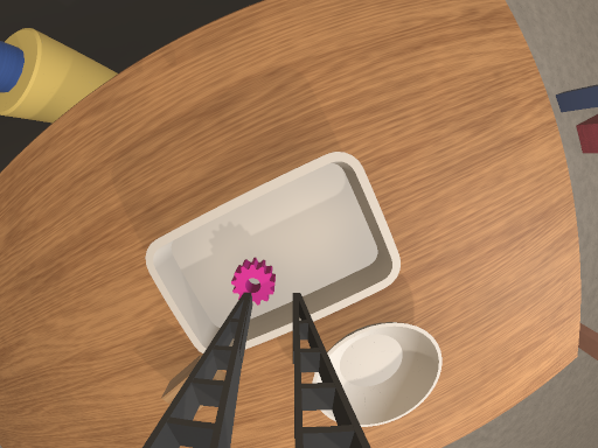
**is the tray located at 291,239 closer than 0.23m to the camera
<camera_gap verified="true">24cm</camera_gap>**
Nope

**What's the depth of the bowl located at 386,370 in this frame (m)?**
0.264m

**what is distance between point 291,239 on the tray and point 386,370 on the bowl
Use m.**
0.158m

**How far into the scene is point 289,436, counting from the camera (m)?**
0.28m

